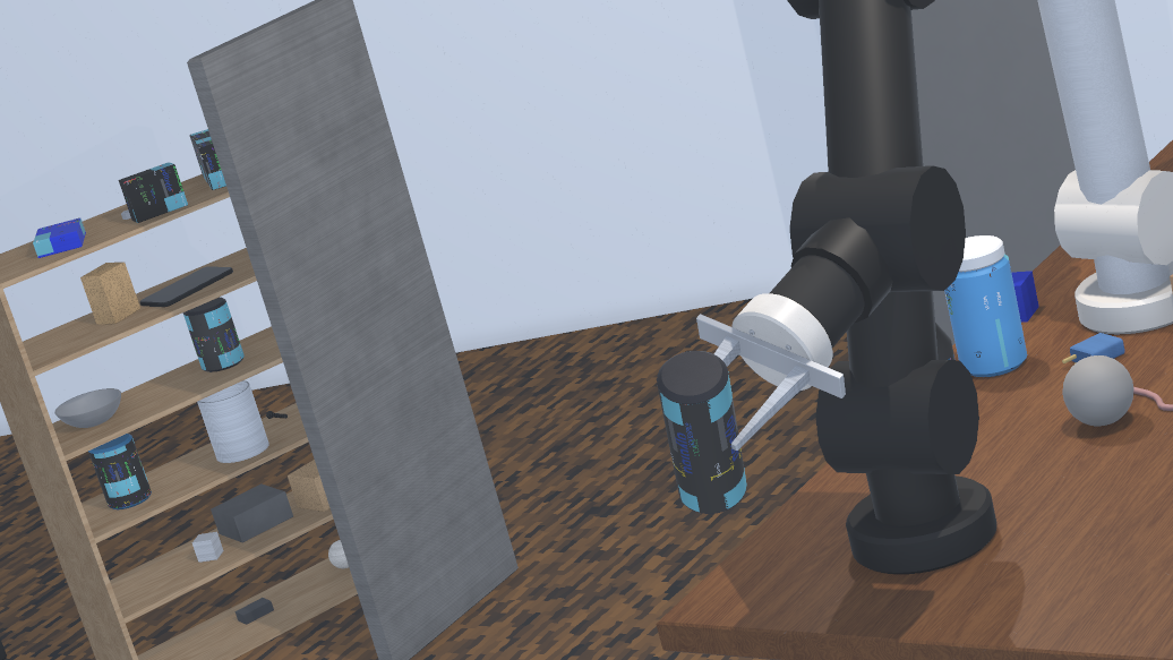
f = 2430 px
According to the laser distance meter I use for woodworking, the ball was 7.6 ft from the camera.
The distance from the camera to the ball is 7.6 ft.
